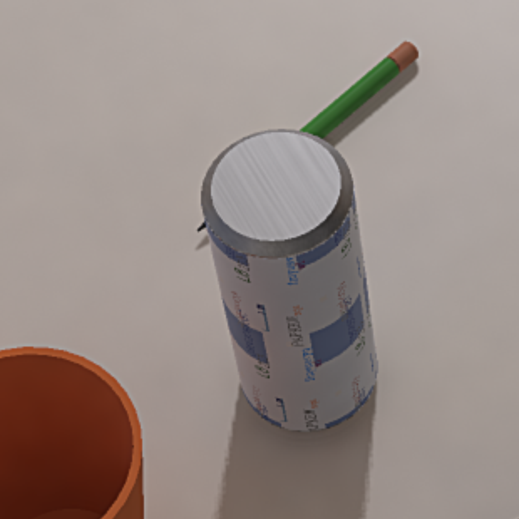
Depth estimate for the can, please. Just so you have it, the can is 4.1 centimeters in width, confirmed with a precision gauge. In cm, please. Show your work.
Actual span ≈ 4.1 cm (from the question)
Endpoints: (221, 294), (363, 266)
Span in pixels = √((363 - 221)² + (294 - 266)²) = 145 px
Focal length ≈ 2700 px
Depth = focal length × actual span / span in pixels = 2700 × 4.1 / 145 = 76.3 cm
